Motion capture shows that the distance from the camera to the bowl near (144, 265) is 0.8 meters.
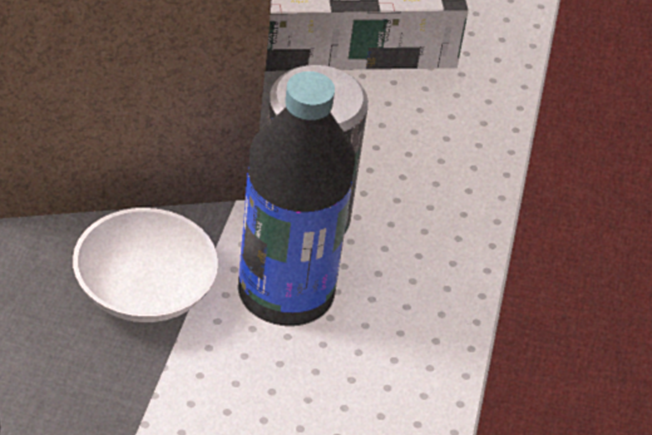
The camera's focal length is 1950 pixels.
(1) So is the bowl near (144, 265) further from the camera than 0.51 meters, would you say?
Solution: yes
